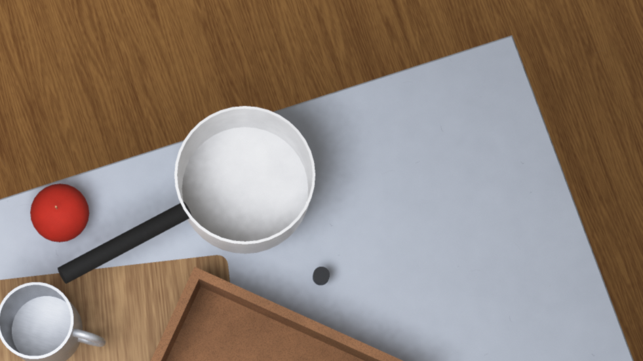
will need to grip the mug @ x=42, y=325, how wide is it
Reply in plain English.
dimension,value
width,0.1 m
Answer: 0.1 m
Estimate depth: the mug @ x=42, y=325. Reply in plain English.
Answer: The camera is 1.91 m from the mug @ x=42, y=325.
